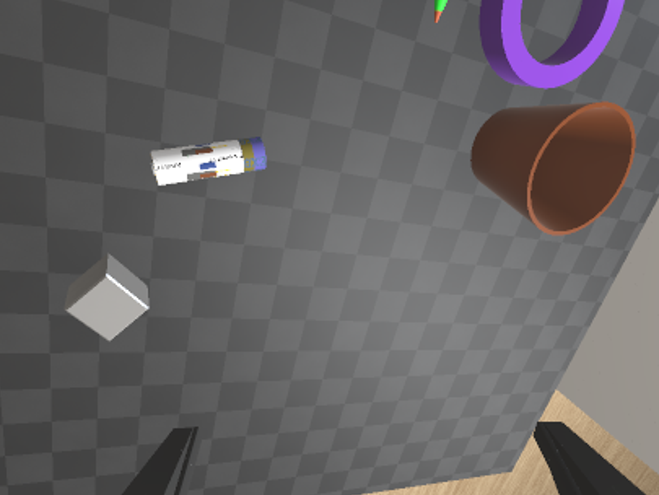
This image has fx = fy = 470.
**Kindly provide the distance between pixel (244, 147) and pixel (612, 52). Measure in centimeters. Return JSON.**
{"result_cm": 31.8}

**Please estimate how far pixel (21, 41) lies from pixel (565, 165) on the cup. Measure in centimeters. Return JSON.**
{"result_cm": 37.9}

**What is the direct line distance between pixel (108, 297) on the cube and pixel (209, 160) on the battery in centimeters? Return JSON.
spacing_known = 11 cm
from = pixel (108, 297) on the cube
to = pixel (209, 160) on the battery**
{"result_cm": 11}

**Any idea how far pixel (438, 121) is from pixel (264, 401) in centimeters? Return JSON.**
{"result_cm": 28.7}

